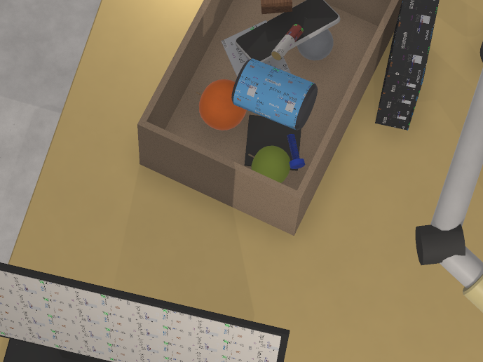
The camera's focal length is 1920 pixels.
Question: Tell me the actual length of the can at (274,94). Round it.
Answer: It measures roughly 12 cm.

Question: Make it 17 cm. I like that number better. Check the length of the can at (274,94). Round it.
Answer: Somewhere around 12 cm.

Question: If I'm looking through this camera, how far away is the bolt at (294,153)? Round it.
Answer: 288 cm.

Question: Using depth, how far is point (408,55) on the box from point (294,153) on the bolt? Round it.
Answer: My estimate is 24 cm.

